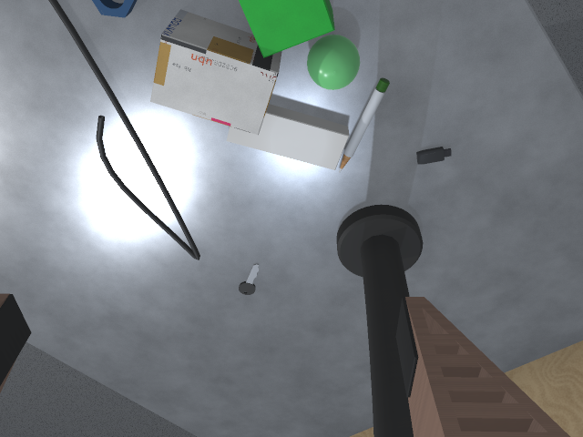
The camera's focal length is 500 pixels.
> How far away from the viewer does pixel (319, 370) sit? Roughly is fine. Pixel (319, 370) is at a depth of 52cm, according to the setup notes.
52cm
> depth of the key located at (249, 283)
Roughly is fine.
about 44cm
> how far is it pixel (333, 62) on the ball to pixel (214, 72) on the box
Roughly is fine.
about 7cm
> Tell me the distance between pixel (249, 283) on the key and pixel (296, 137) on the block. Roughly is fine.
about 16cm
